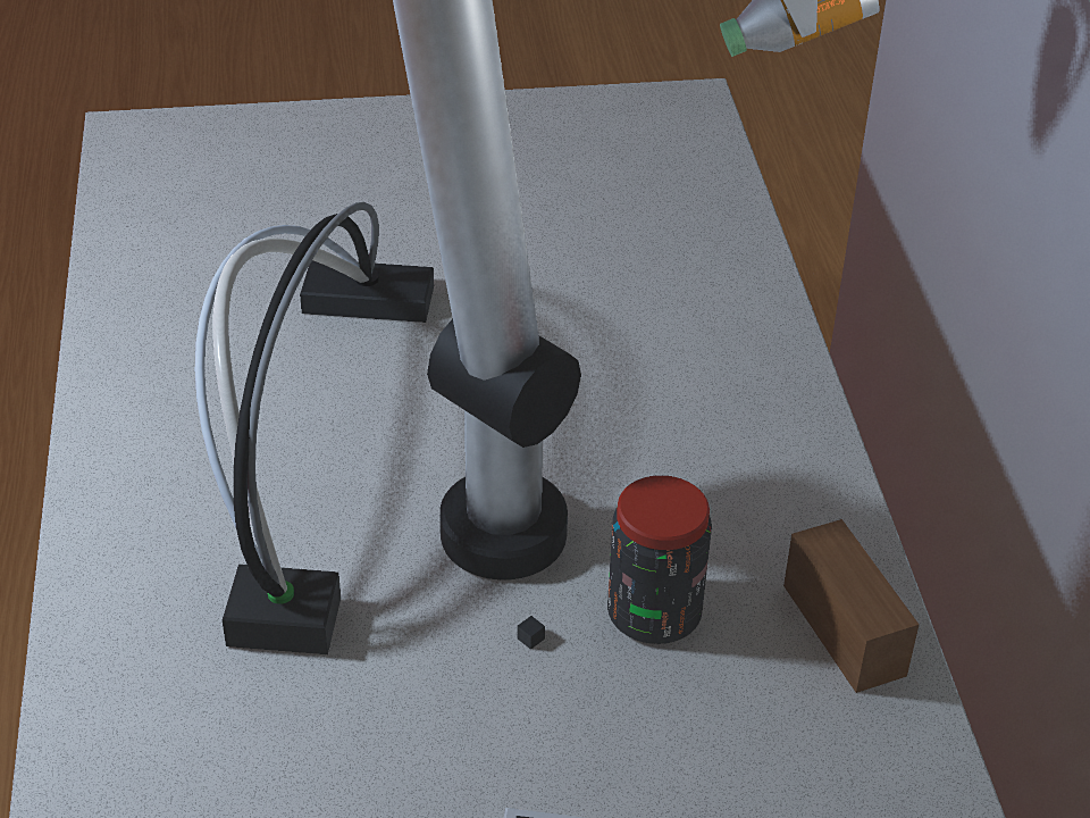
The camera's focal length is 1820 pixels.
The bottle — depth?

154 centimetres

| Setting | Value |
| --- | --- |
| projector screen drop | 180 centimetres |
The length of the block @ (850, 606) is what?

14 centimetres

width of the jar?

8 centimetres

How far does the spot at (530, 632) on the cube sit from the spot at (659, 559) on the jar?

14 centimetres

